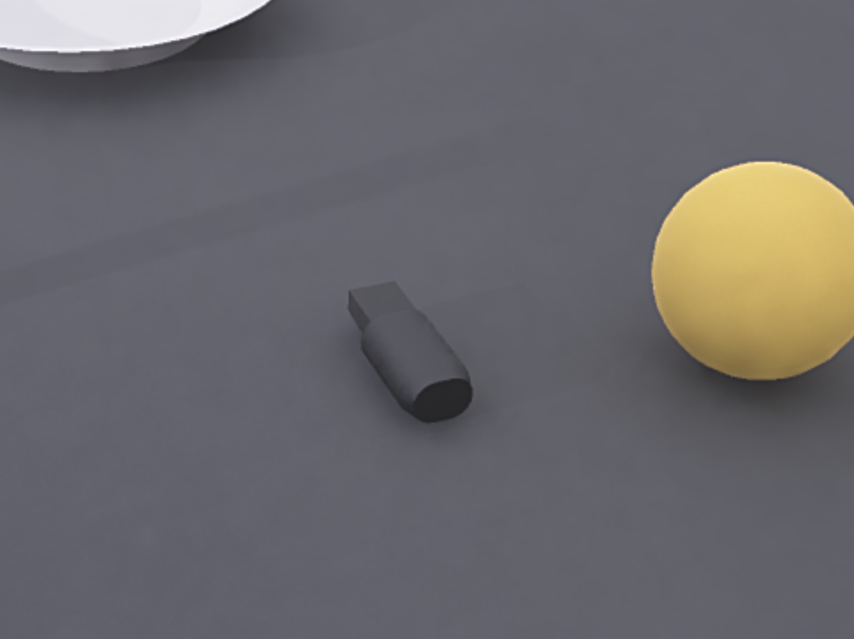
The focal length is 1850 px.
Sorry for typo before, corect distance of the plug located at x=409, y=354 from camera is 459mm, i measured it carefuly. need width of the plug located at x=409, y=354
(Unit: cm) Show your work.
Depth ≈ 45.9 cm (as stated)
Endpoints: (377, 371), (435, 330)
Size in the image = √((435 − 377)² + (371 − 330)²) = 71 px
Physical size = depth × size in the image ÷ focal length = 45.9 × 71 ÷ 1850 = 1.8 cm
